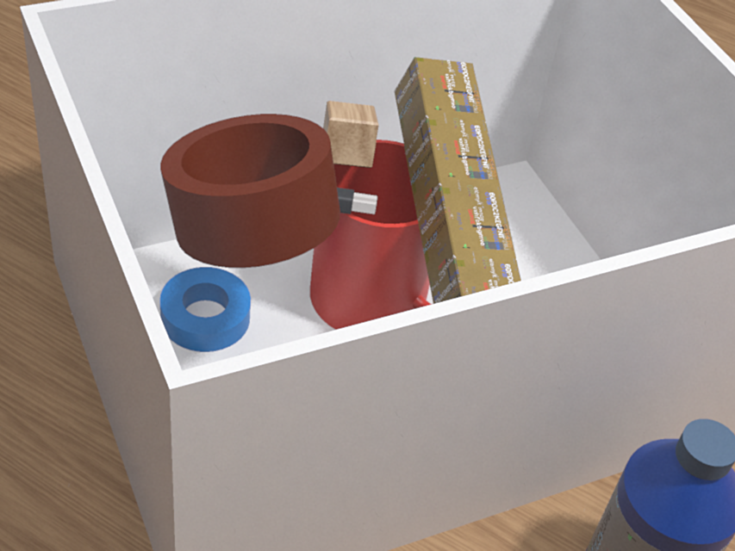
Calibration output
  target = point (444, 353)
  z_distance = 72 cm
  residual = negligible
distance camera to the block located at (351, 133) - 93.5 cm
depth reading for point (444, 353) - 72 cm
